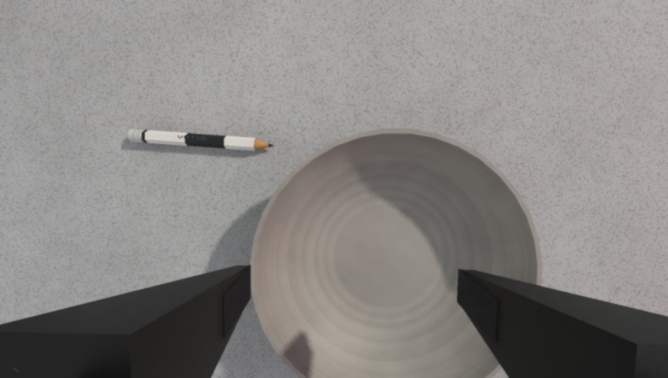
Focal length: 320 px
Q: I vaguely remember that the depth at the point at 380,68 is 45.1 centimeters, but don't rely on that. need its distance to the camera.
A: It's 24.2 centimeters away.
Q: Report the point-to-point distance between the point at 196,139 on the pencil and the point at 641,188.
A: ~34.1 centimeters
